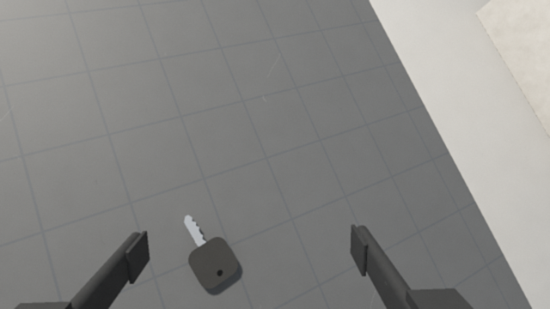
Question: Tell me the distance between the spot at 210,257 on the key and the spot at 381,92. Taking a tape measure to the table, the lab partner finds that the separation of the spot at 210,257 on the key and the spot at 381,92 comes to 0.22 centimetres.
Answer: I think there's been a mix-up: it looks like 21 centimetres, not 0.22 centimetres.

